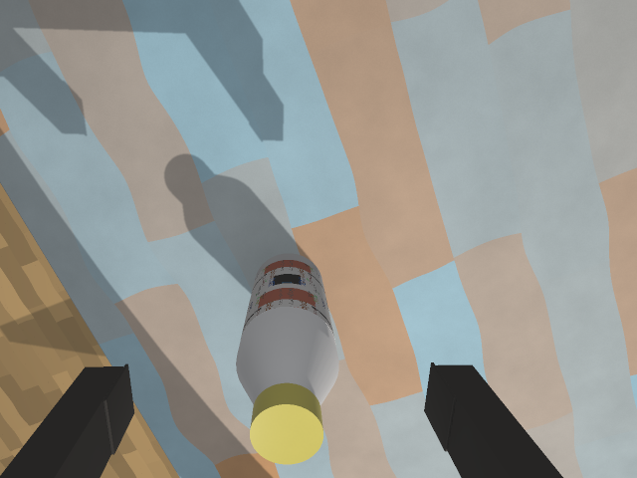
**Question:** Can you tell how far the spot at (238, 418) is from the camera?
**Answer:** The spot at (238, 418) sits about 13 inches away.

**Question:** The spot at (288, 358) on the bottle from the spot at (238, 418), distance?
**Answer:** About 7.7 inches, straight-line.

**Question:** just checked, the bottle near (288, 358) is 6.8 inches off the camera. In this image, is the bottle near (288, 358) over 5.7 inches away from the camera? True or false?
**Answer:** true

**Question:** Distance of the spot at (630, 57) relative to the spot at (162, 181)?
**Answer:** It comes to 12.8 inches.

